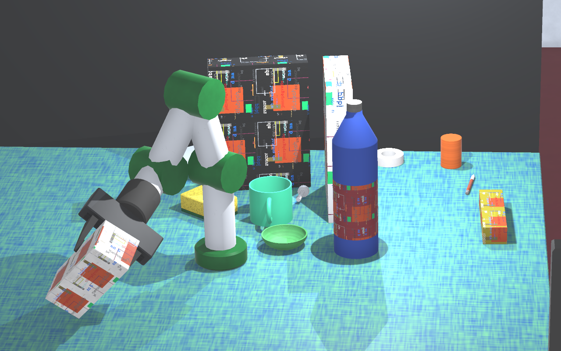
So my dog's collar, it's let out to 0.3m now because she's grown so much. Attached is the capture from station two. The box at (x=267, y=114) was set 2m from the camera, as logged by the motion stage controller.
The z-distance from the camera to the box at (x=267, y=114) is 2m.
